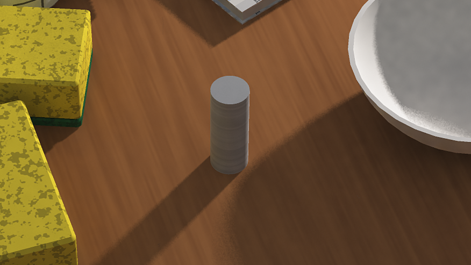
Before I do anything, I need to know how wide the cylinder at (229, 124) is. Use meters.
0.021 m

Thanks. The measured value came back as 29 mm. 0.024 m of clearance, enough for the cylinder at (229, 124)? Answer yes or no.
no

